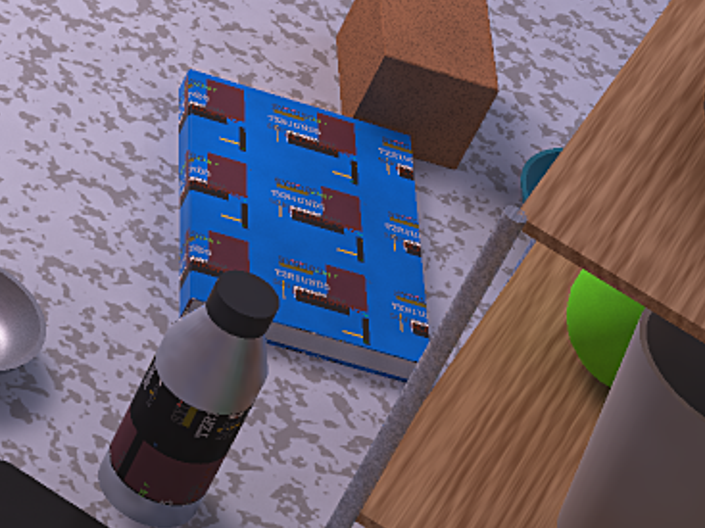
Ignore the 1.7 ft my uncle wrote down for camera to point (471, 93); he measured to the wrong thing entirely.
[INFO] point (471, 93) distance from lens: 5.8 ft
